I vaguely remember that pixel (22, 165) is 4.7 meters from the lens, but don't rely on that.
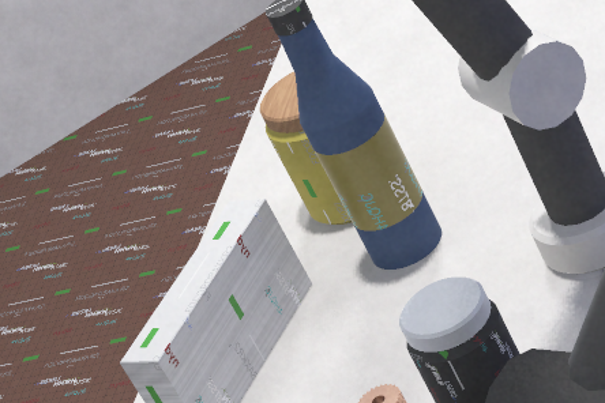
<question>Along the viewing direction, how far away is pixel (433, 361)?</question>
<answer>Approx. 1.28 meters.</answer>
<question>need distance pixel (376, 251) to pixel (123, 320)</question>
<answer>Approx. 1.81 meters.</answer>
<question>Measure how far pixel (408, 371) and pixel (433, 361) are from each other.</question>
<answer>Approx. 0.22 meters.</answer>
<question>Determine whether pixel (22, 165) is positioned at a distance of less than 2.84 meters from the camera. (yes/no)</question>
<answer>No.</answer>
